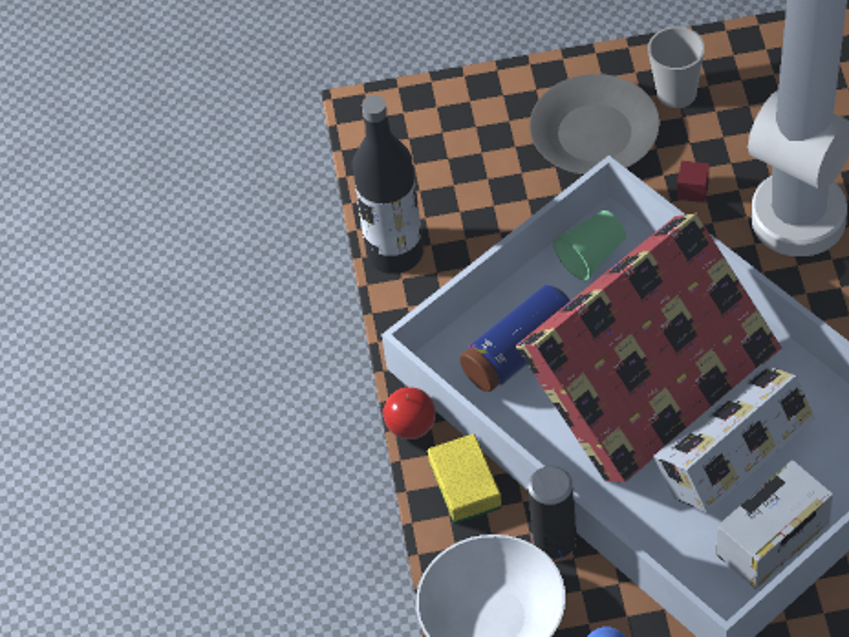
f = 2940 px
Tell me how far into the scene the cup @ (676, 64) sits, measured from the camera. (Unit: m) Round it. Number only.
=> 4
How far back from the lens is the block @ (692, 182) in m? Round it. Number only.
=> 3.9
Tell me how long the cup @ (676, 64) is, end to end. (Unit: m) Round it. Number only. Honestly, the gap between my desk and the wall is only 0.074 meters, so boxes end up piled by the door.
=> 0.1
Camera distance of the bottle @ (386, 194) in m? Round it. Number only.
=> 3.7
